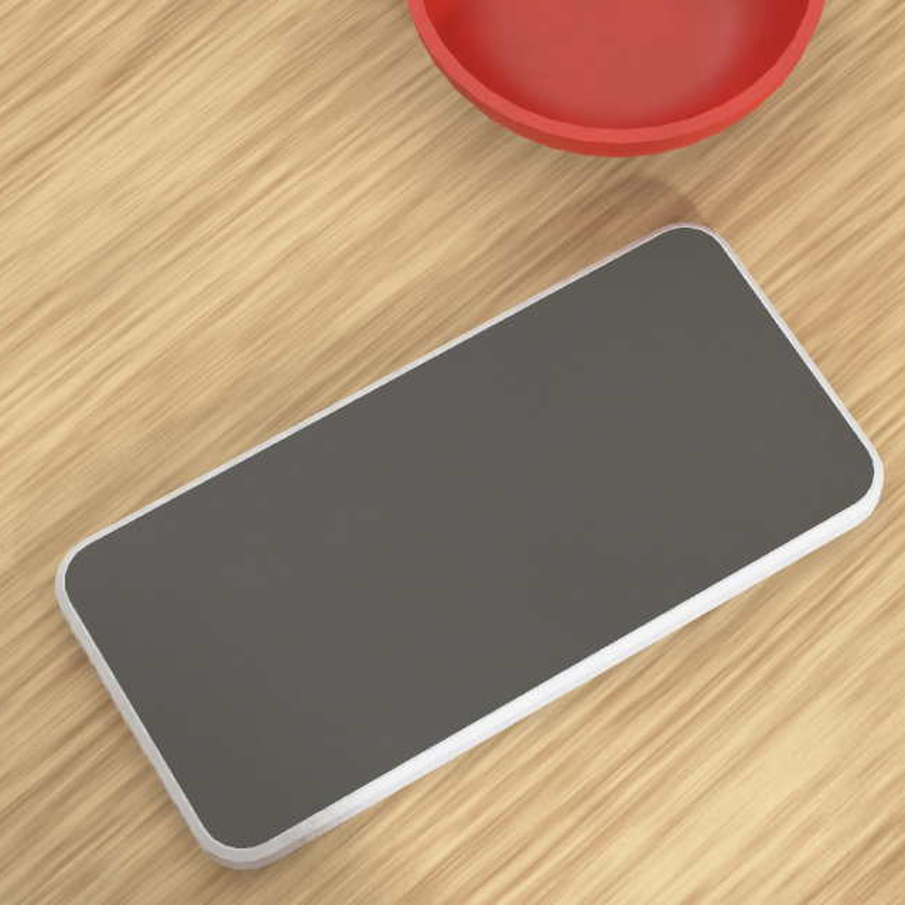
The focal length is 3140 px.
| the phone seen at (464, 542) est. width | 7 cm |
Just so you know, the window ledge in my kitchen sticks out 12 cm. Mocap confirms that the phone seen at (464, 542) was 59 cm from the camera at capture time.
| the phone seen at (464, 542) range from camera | 59 cm |
